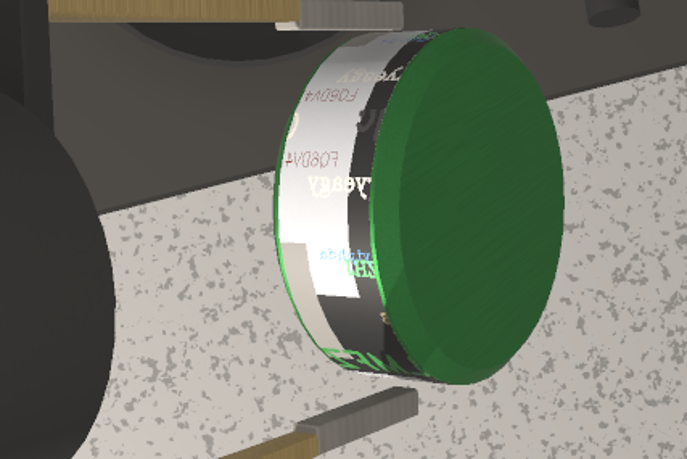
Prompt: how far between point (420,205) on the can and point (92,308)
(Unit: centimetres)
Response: 11.5

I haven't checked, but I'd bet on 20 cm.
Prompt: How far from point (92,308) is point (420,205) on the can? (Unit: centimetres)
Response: 11.5

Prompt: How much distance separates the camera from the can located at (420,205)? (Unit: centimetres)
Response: 30.9

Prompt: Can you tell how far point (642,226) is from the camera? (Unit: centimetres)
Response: 142.2

